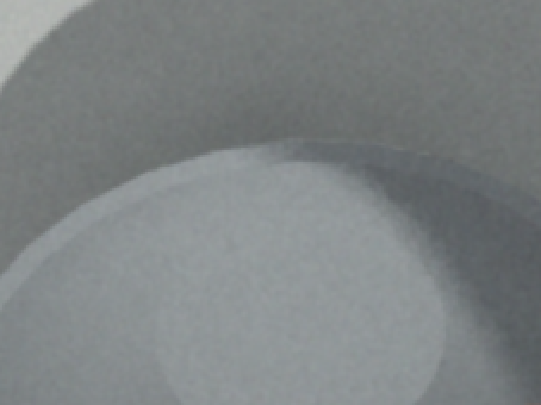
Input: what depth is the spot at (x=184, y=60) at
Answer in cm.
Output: 12.9 centimeters
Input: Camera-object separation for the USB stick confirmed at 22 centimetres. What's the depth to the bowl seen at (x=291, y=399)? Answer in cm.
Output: 15.9 centimeters
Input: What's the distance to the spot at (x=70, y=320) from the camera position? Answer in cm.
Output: 13 centimeters
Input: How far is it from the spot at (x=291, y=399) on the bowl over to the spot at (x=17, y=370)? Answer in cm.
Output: 6.5 centimeters
